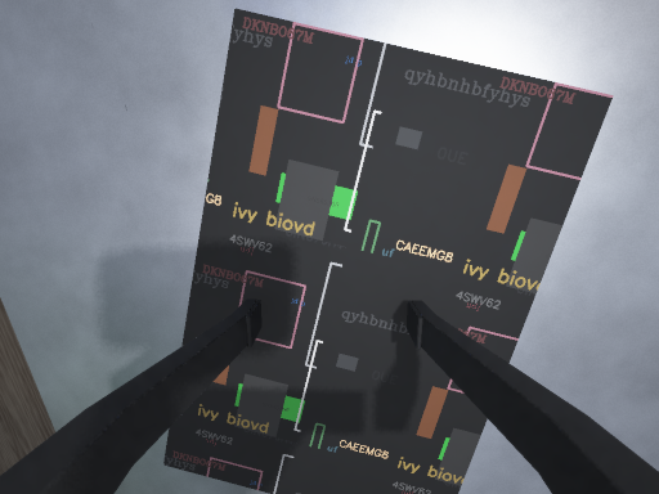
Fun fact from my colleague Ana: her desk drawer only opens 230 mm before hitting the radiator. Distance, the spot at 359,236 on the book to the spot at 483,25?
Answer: Approx. 119 mm.
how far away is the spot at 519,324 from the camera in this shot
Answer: Approx. 159 mm.
